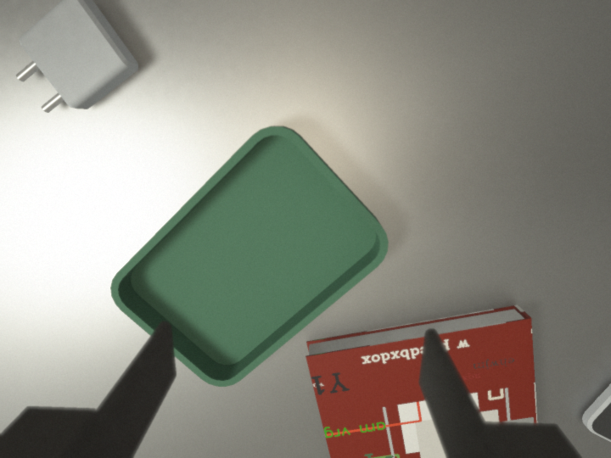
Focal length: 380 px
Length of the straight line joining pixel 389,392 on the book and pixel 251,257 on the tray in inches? 4.8 in.
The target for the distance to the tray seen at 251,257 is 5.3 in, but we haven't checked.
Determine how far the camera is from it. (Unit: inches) 9.1 in.
